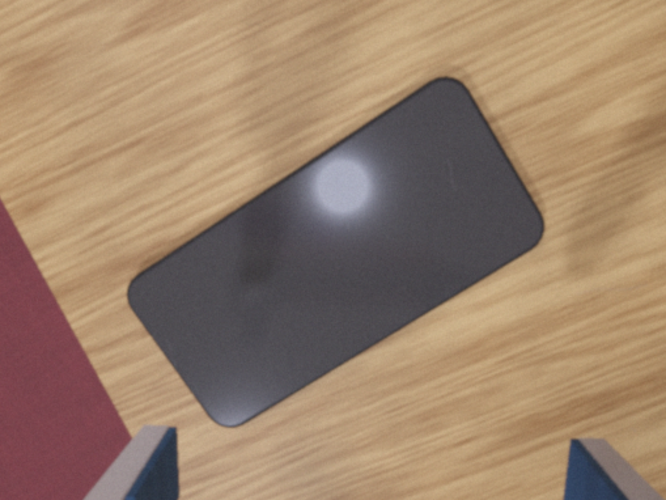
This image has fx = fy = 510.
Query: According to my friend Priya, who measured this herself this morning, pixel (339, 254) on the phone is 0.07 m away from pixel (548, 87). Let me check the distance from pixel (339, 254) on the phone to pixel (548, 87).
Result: I get 0.07 m.
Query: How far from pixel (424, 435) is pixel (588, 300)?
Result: I get 0.06 m.
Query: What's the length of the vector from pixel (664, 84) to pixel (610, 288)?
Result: Straight line: 0.055 m.
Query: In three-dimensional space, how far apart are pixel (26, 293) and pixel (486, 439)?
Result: Straight line: 0.139 m.
